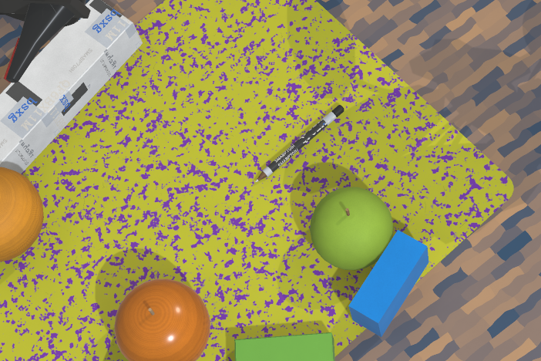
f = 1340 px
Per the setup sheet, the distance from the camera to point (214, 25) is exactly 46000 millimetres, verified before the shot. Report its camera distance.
Roughly 1192 millimetres. The 46000 millimetres figure must have the wrong number or unit.
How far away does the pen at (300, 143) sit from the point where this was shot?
1127 millimetres
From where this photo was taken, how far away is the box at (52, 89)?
1144 millimetres
